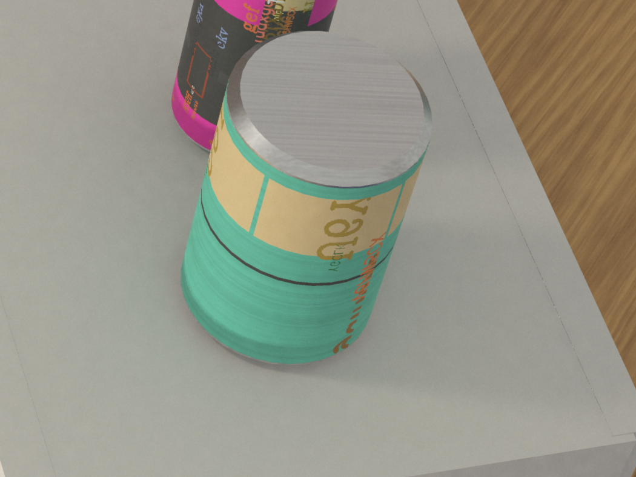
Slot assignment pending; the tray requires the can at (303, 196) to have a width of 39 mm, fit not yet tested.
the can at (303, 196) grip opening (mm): 73
